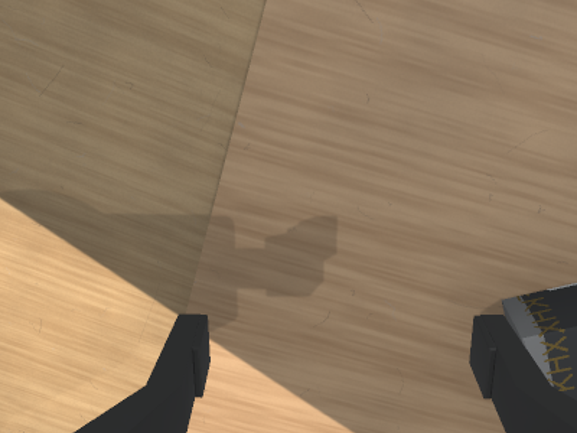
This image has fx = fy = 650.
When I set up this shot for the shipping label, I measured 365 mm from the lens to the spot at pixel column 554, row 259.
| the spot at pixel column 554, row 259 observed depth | 365 mm. |
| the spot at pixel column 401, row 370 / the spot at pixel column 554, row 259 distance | 111 mm. |
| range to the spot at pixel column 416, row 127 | 339 mm. |
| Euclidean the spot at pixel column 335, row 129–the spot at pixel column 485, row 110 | 78 mm. |
